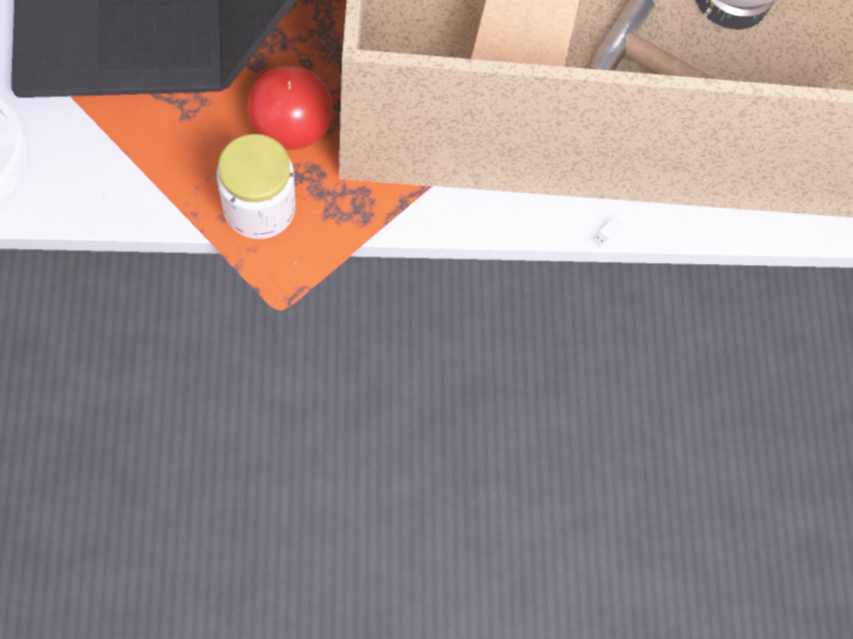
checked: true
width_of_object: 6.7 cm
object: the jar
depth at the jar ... 104.3 cm
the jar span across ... 6.7 cm
